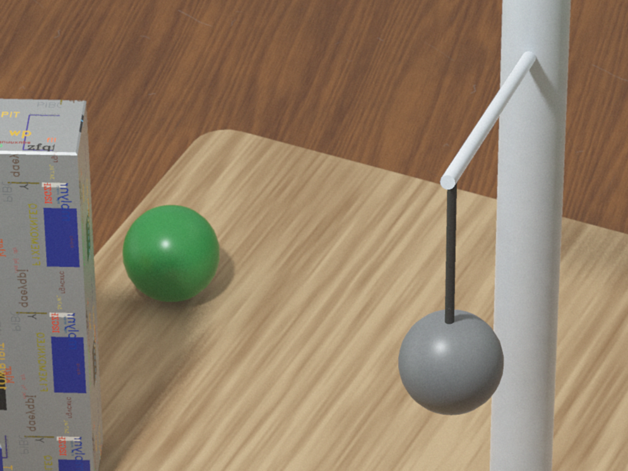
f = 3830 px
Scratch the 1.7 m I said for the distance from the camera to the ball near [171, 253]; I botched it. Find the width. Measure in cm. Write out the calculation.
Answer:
Distance from the camera: about 174.4 cm
Opposite edges: (122, 253), (219, 253)
Apparent span = 219 - 122 = 97 px
True span = distance from the camera * apparent span / focal length = 174.4 * 97 / 3830 = 4.4 cm
